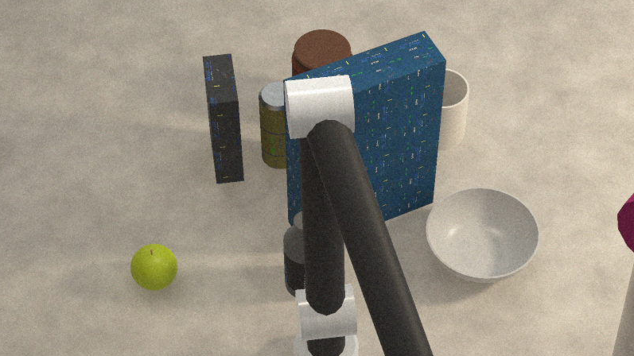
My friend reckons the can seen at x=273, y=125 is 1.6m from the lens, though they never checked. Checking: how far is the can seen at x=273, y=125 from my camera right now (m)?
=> 1.96m
